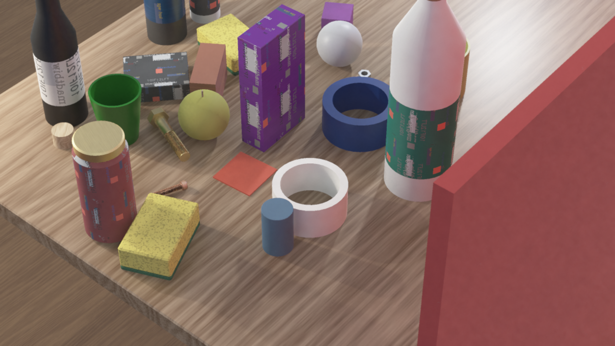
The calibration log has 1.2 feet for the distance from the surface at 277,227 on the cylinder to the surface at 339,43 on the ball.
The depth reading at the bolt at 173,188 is 5.2 feet.
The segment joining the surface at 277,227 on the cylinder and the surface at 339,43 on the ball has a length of 1.2 feet.
